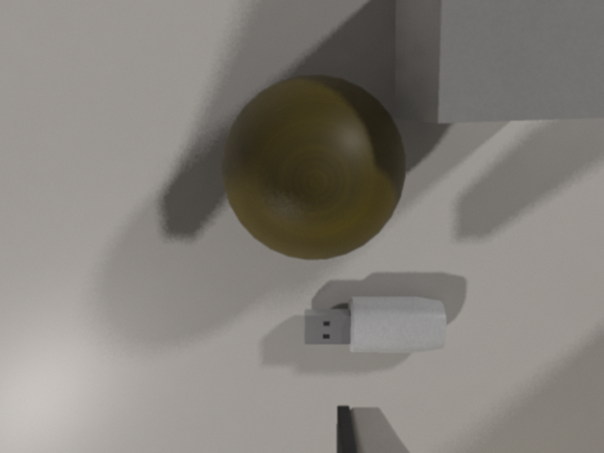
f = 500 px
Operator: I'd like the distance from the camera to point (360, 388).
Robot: 144 mm
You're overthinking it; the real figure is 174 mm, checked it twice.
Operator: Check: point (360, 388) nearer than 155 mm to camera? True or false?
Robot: False
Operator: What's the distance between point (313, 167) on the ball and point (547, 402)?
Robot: 130 mm
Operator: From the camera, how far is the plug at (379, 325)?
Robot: 153 mm
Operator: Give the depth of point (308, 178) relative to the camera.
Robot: 109 mm
